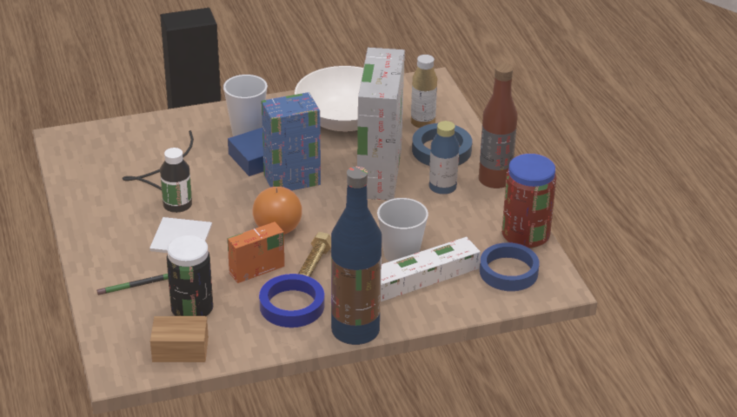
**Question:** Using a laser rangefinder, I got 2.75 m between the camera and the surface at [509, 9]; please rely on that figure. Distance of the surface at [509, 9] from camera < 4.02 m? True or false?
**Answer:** true

